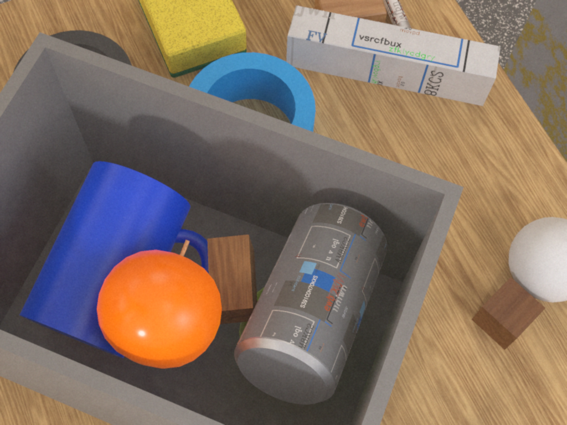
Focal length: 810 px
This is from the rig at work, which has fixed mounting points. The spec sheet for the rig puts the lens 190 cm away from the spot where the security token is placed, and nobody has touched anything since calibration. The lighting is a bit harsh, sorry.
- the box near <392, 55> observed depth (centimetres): 70
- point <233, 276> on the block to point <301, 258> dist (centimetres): 5
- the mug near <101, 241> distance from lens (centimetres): 52
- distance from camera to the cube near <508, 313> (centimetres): 62
